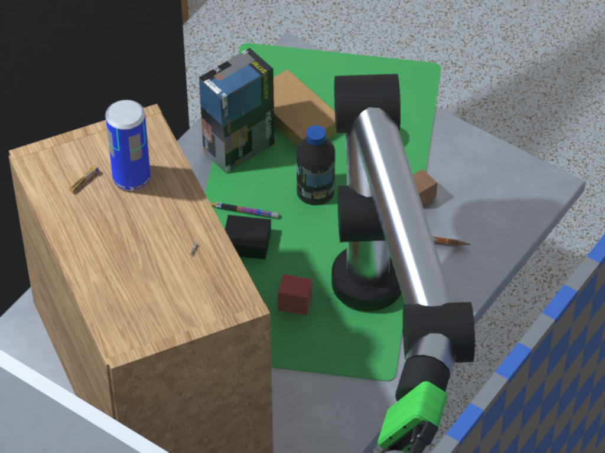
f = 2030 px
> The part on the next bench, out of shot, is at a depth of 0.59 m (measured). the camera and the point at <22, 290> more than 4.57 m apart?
no
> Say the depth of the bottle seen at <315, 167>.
3.16 m
